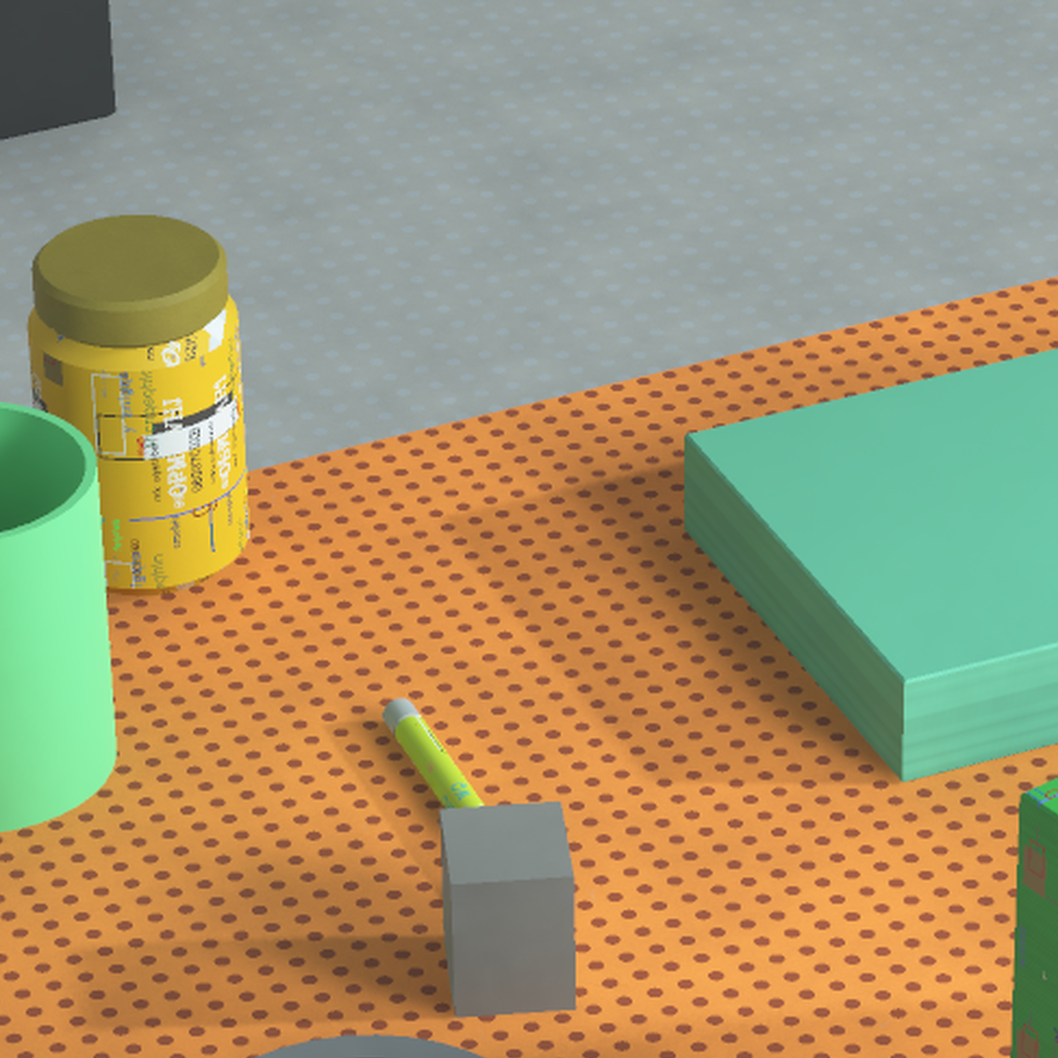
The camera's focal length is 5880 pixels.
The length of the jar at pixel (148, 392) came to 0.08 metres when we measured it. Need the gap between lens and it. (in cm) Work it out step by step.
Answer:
Real size = 8.0 cm, as given
Opposite edges: (127, 215), (147, 595)
Size in the image = √((147 - 127)² + (595 - 215)²) = 381 px
Distance from the camera = focal length · real size / size in the image = 5880 · 8.0 / 381 = 123.5 cm
